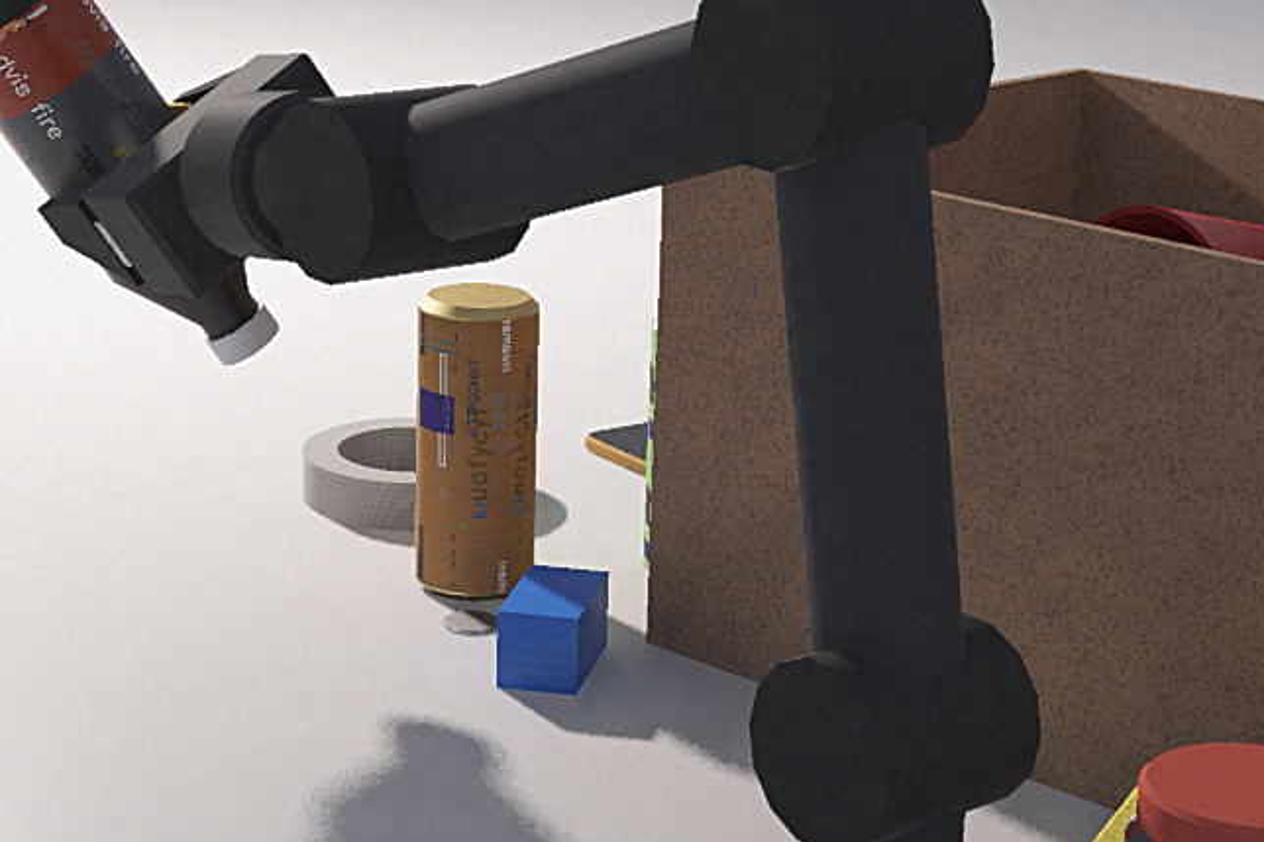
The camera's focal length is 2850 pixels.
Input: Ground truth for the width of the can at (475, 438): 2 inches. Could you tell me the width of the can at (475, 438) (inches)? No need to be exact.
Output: It's 2 inches, as stated.
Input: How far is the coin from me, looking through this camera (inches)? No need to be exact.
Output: Depth: 47 inches.
